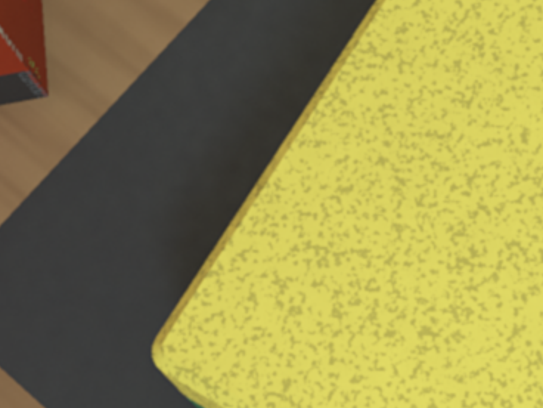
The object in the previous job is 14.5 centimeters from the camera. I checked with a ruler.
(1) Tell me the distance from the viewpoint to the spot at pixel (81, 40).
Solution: 30.6 centimeters
